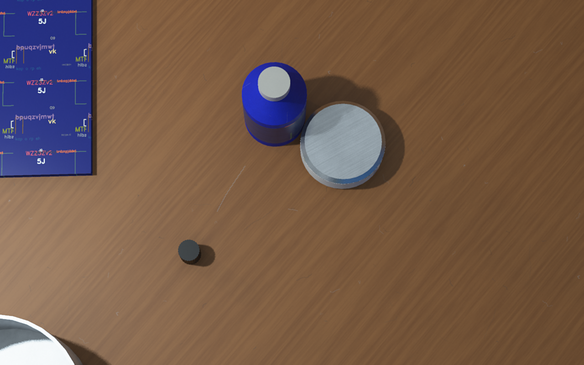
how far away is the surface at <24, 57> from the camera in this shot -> 1.4m
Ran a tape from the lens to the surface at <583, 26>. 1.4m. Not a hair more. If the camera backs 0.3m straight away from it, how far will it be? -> 1.7m
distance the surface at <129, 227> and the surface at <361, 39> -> 0.3m
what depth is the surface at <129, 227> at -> 1.4m
